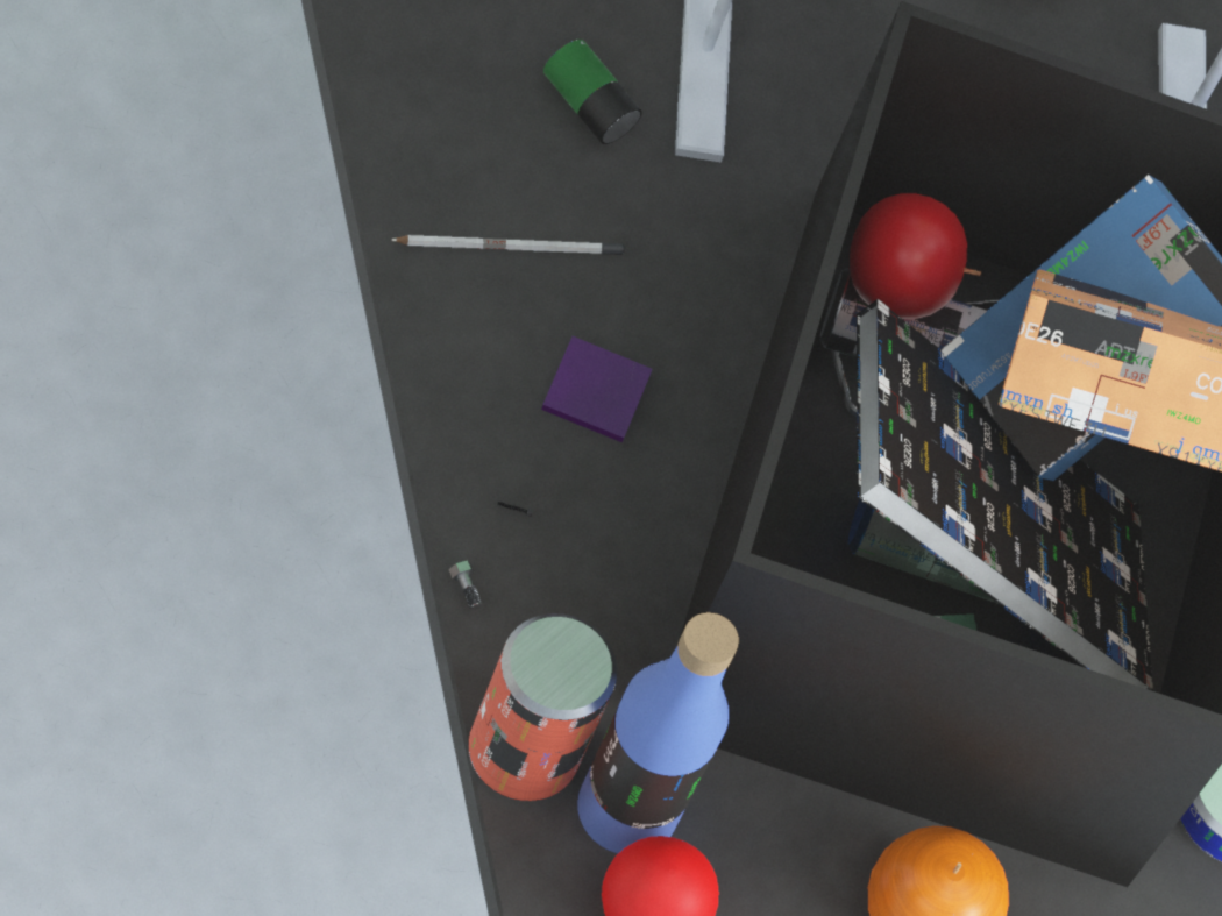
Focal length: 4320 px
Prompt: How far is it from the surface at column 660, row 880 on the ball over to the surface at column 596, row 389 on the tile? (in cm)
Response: 35 centimeters or so.

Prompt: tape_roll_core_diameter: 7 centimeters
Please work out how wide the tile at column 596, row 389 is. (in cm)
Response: Approximately 5 centimeters.

